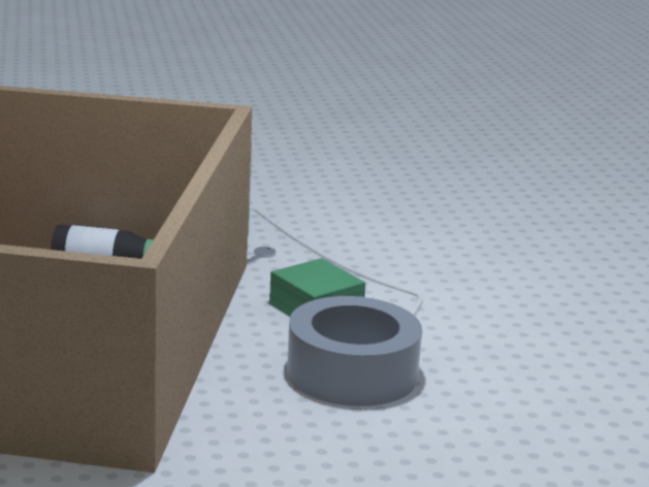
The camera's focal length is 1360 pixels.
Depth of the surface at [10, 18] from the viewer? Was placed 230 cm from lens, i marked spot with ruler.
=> Measured from the camera, the surface at [10, 18] is 230 cm away.
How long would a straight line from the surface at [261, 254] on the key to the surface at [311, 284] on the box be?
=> In the real scene, the surface at [261, 254] on the key and the surface at [311, 284] on the box are separated by 15.2 cm, point to point.
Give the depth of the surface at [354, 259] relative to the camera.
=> The surface at [354, 259] sits 142.1 cm from the camera.
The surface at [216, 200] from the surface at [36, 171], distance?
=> The 3D distance between the surface at [216, 200] and the surface at [36, 171] comes to 27.7 cm.
